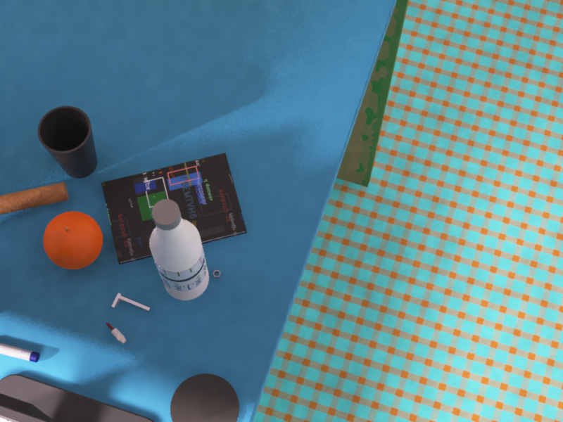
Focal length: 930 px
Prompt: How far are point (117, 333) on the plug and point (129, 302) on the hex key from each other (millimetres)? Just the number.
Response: 43

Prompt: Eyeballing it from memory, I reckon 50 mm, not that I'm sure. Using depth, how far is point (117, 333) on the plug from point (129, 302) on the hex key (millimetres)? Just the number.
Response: 43

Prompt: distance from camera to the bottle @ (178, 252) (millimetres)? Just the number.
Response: 1066

